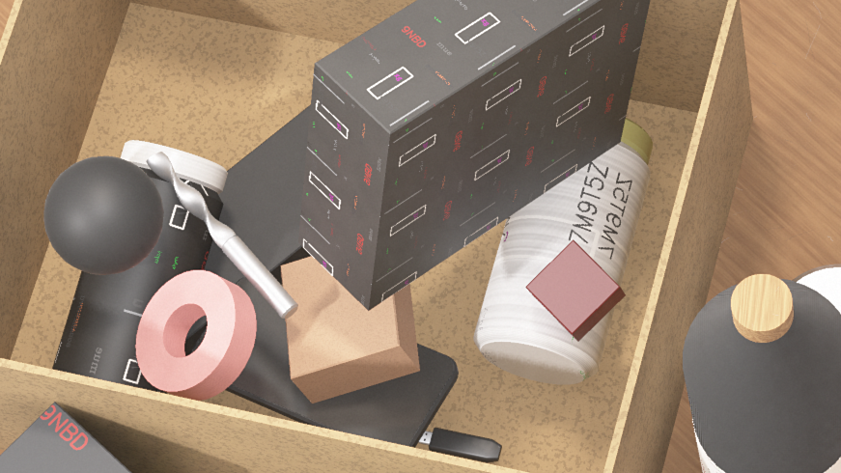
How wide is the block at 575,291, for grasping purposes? About 0.04 metres
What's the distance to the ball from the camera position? About 1.85 metres
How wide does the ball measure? About 0.07 metres
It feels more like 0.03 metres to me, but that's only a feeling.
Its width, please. About 0.07 metres
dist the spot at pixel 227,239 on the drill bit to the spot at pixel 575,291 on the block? About 0.2 metres
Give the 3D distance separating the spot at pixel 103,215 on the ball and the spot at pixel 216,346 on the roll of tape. About 0.1 metres
